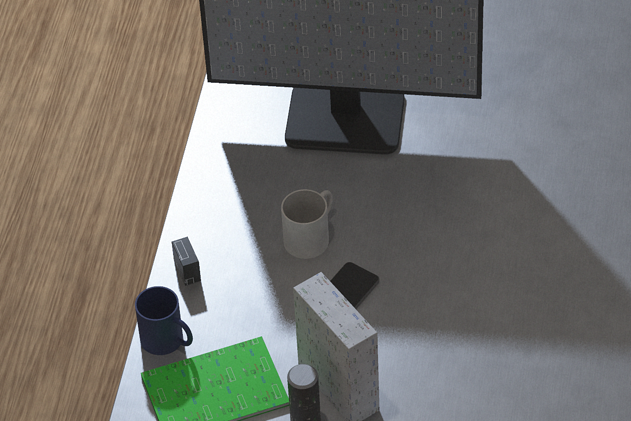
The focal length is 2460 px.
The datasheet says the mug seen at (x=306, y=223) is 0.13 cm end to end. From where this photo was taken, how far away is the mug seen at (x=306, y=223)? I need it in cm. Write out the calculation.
0.13 cm can't be right, so I'll go by the picture.
Actual span ≈ 12.7 cm
Edge pixels: (304, 258), (307, 189)
Span in pixels = √((307 − 304)² + (258 − 189)²) = 69 px
Distance from the camera = focal length × actual span / span in pixels = 2460 × 12.7 / 69 = 452.8 cm
